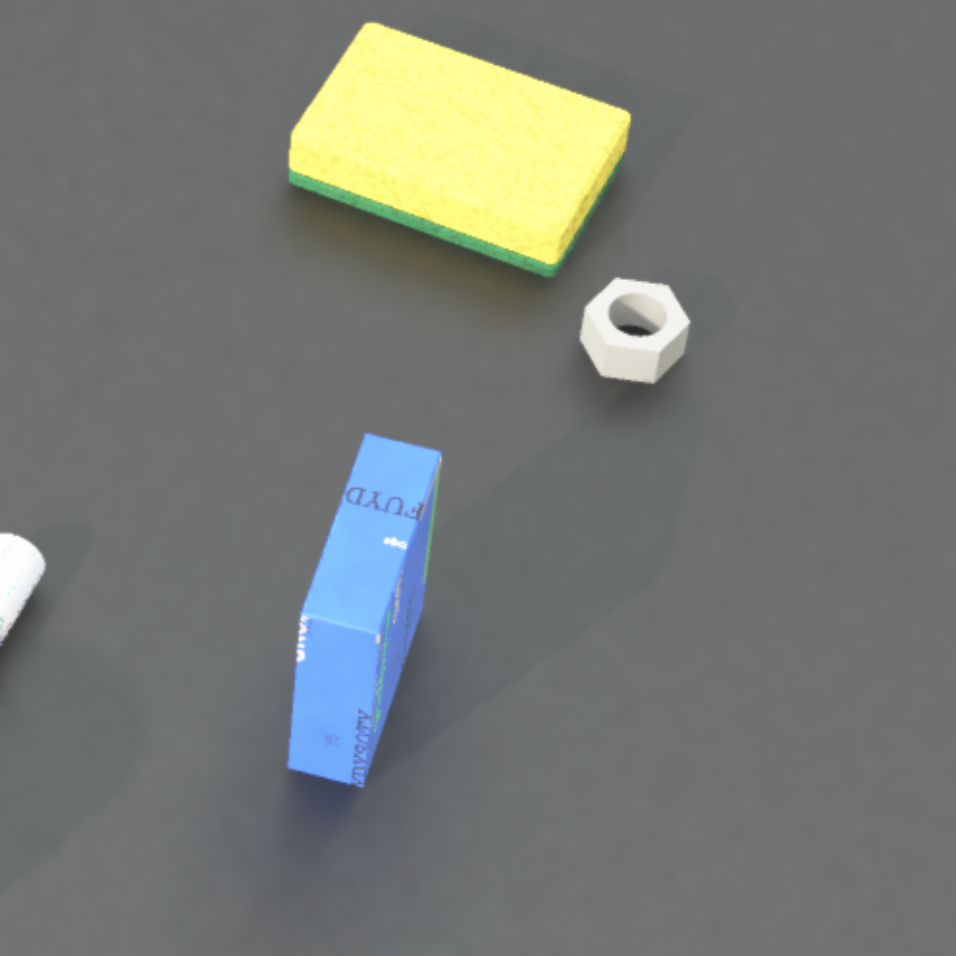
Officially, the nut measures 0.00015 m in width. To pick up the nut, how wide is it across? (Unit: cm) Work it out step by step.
0.00015 m can't be right, so I'll go by the picture.
Distance from the camera ≈ 127.3 cm
Endpoints: (582, 323), (685, 338)
Span in pixels = √((685 - 582)² + (338 - 323)²) = 104 px
Focal length ≈ 3620 px
Actual span = distance from the camera · span in pixels / focal length = 127.3 · 104 / 3620 = 3.7 cm
